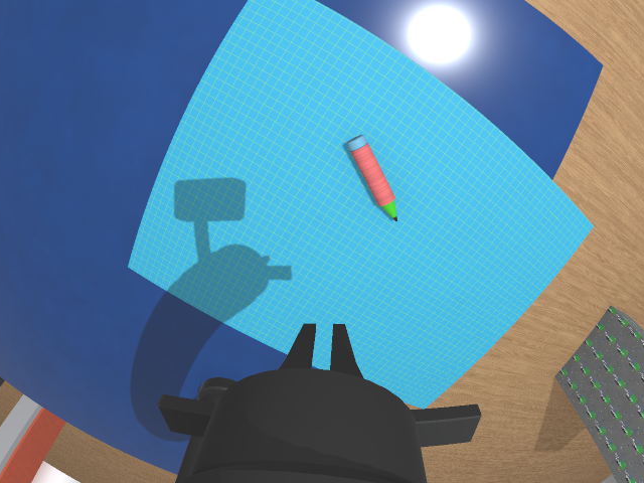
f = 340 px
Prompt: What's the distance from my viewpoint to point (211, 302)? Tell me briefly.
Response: Roughly 0.407 metres.

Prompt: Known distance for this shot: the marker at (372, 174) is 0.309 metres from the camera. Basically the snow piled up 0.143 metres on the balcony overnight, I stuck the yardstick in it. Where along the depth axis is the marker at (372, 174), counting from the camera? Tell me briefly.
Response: The stated value is 0.309 metres.

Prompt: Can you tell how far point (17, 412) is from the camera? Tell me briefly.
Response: Depth: 1.05 metres.

